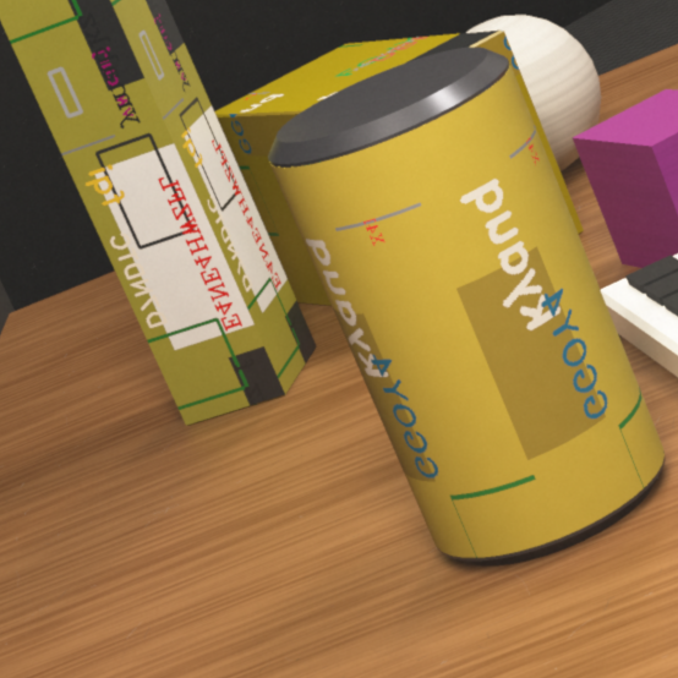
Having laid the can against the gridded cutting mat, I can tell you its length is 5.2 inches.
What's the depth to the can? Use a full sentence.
The range from the camera to the can is 24.1 inches.
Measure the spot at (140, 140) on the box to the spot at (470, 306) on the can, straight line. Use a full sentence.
The vector from the spot at (140, 140) on the box to the spot at (470, 306) on the can has a length of 9.8 inches.
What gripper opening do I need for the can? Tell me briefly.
Width-wise, the can comes in at 2.5 inches.
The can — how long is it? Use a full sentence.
The overall length of the can works out to 5.2 inches.
